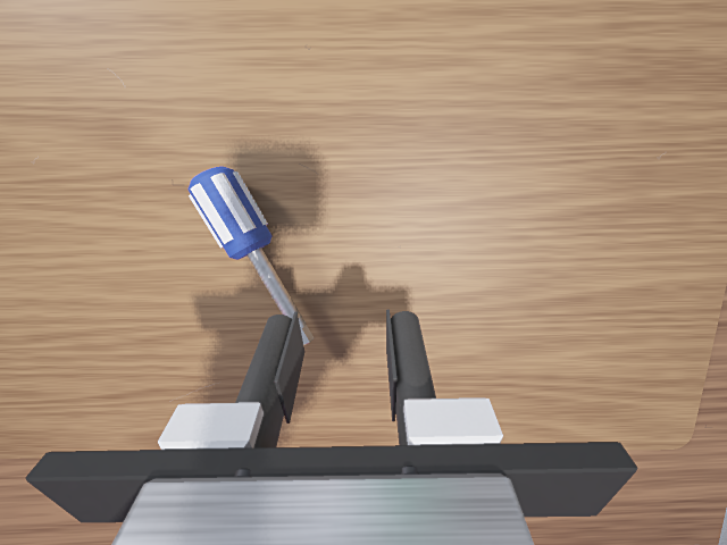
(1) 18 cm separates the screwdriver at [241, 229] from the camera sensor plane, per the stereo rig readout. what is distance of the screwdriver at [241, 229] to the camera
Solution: 18 cm
